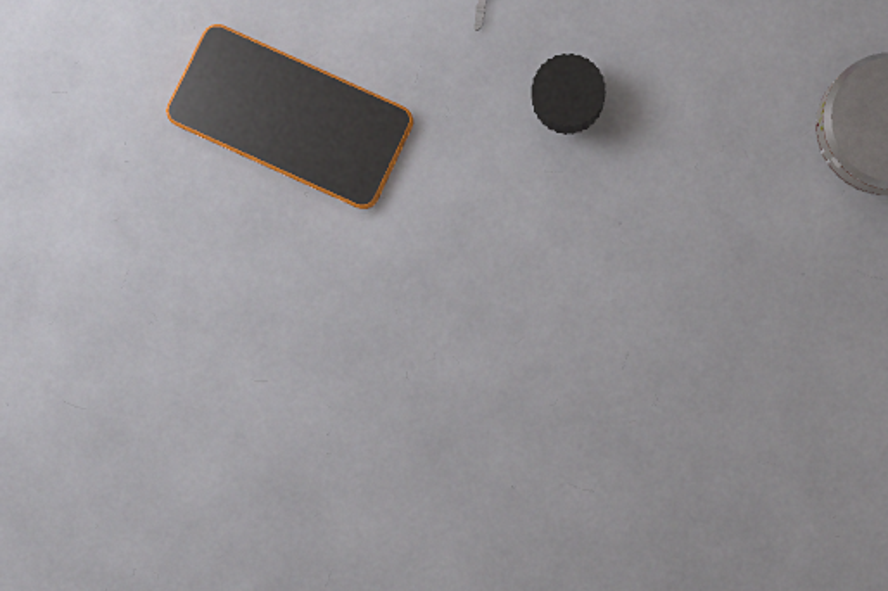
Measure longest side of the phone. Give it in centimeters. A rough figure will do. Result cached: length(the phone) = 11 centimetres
The true length of the phone, not its pixel size, is 11 centimetres.
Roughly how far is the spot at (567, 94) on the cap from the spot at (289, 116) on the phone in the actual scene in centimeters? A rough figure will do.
As the crow flies, the spot at (567, 94) on the cap to the spot at (289, 116) on the phone is 13 centimetres.
